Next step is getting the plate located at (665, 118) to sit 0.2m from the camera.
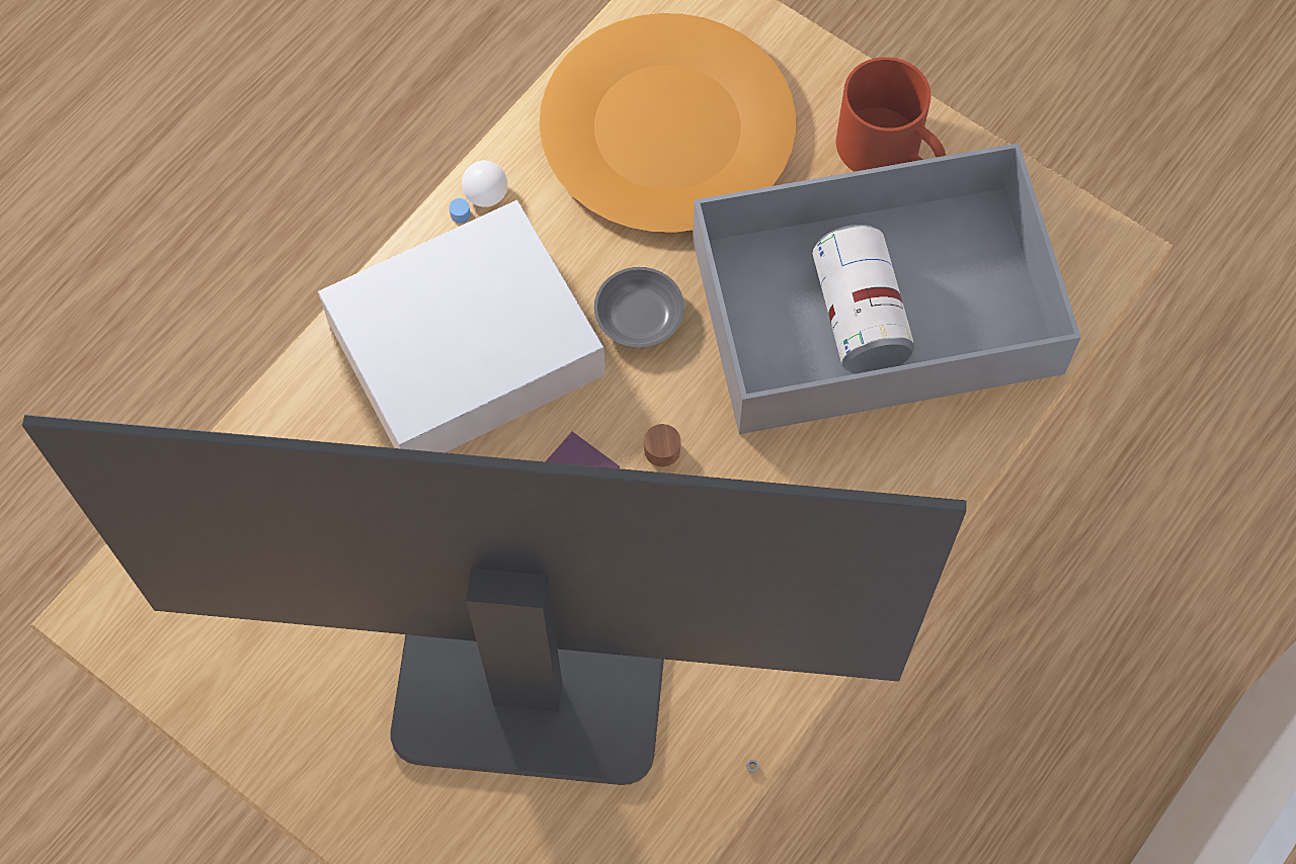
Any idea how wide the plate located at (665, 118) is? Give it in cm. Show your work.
Distance: about 189.3 cm
Edges: (557, 178), (772, 59)
Size in the image = sqrt((772 - 557)^2 + (178 - 59)^2) = 246 px
Focal length: about 2000 px
Real size = distance * size in the image / focal length = 189.3 * 246 / 2000 = 23.3 cm
